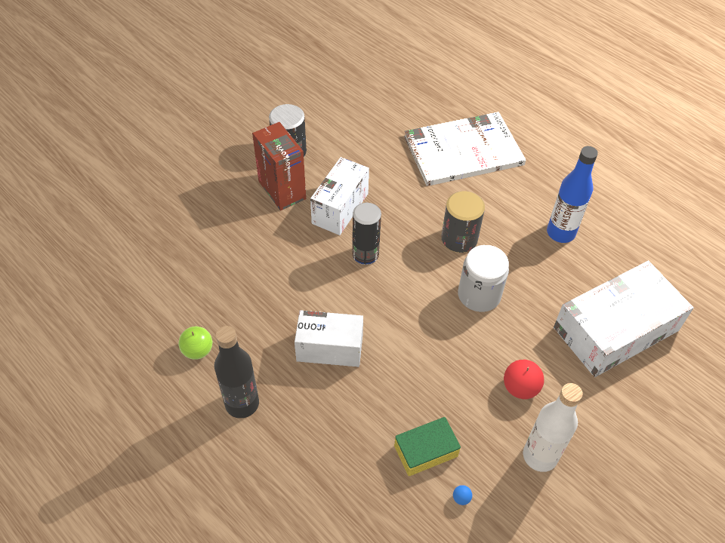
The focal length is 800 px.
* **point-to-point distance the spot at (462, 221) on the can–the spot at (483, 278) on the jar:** 0.14 m
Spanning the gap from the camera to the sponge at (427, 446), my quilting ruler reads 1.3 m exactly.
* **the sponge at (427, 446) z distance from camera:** 1.3 m
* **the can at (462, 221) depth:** 1.5 m
